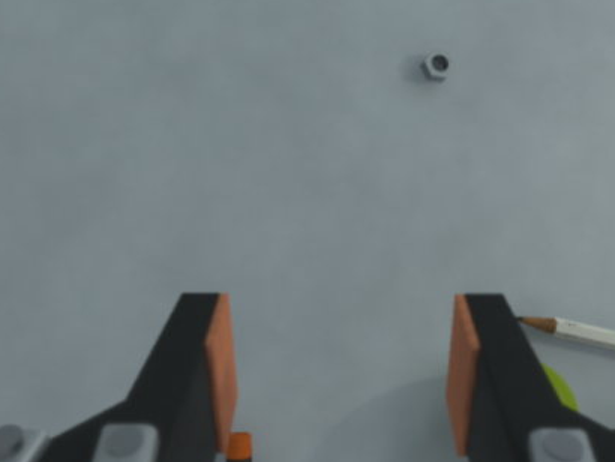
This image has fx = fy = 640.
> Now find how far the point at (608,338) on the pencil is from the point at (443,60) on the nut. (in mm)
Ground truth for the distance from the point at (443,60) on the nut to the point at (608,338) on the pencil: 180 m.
That 180 m doesn't fit this picture. I'd estimate 183 mm.
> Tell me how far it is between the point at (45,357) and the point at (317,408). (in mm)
Close to 139 mm.
